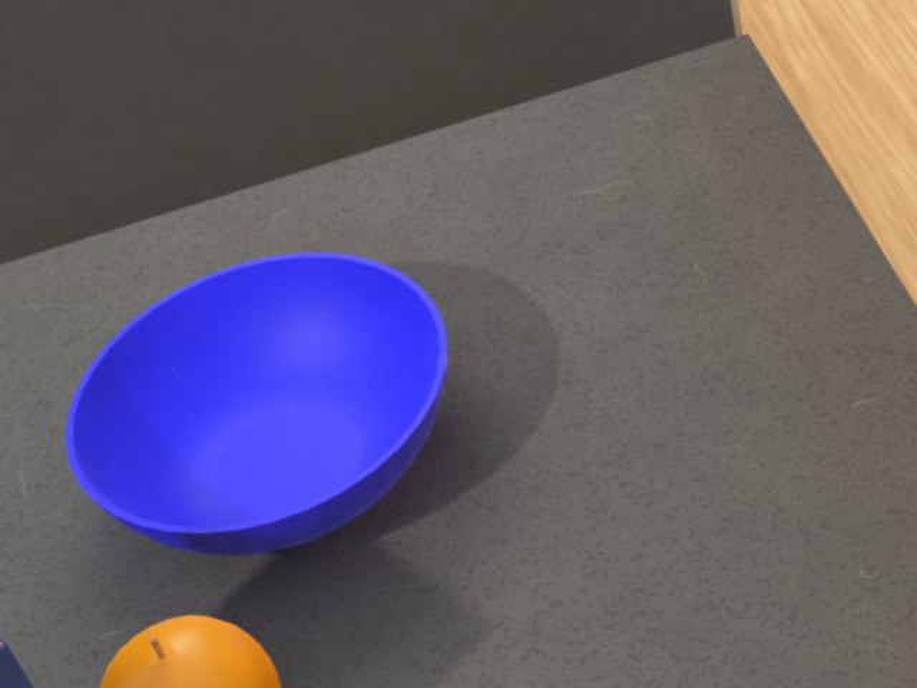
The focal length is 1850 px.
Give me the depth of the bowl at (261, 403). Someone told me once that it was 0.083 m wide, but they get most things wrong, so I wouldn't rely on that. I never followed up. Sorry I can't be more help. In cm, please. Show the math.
Actual span ~ 16.2 cm
Endpoints: (85, 489), (442, 323)
Span in pixels = sqrt((442 - 85)**2 + (489 - 323)**2) = 394 px
Depth = focal length * actual span / span in pixels = 1850 * 16.2 / 394 = 76.1 cm
